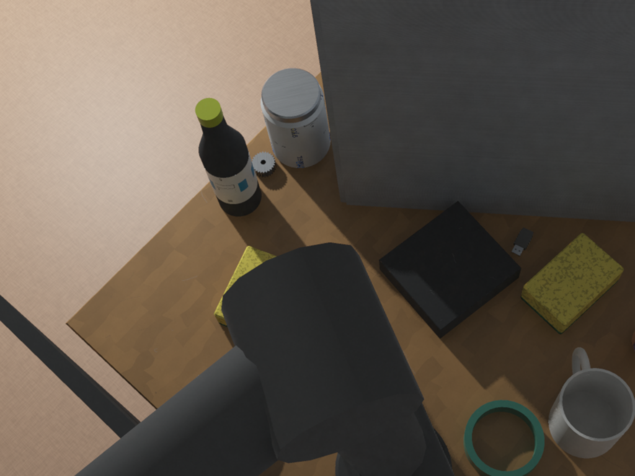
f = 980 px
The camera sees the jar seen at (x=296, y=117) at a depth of 1225 millimetres.
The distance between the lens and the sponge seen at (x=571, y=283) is 1203 millimetres.
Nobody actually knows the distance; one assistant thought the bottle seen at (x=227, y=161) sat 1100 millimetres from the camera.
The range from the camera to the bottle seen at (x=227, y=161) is 1191 millimetres.
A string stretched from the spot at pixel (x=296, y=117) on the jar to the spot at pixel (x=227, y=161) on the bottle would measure 107 millimetres.
